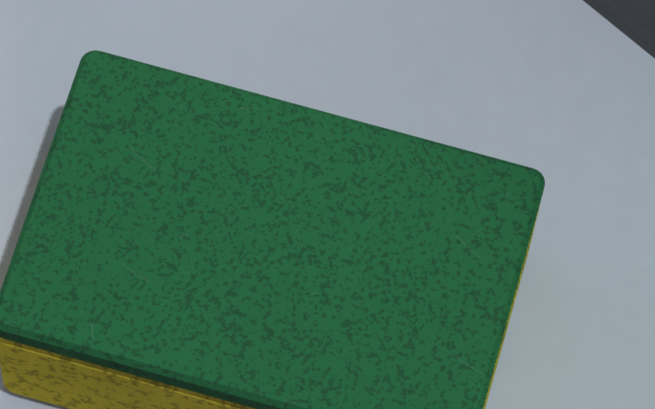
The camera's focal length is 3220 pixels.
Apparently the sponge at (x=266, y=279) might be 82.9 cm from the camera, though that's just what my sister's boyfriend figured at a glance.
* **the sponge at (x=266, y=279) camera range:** 57.8 cm
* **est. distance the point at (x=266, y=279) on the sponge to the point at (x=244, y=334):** 1.1 cm
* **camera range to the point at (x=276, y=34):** 63.7 cm
